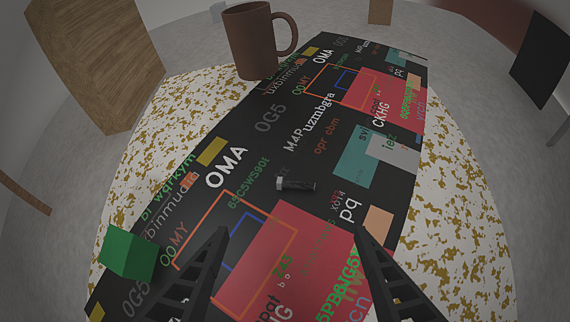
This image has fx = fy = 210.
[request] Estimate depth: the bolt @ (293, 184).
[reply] approximately 0.193 m
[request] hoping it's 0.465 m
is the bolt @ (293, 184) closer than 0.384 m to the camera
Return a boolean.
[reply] true
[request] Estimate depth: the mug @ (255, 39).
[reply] approximately 0.255 m
